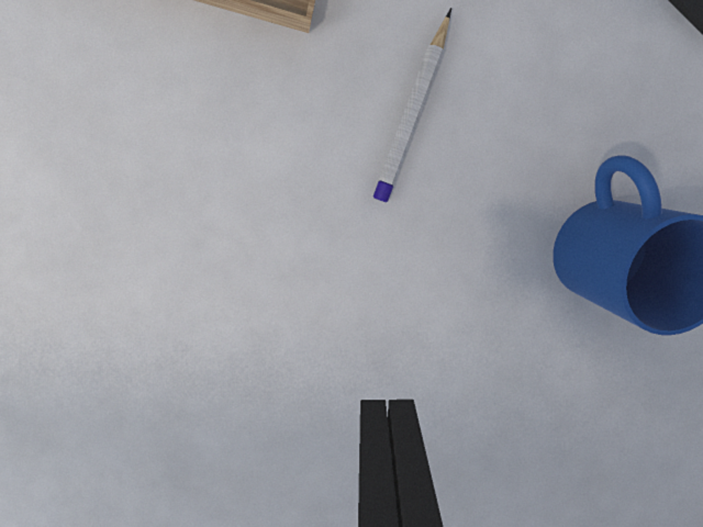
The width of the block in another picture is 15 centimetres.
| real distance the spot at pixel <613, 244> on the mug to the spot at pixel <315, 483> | 28 centimetres |
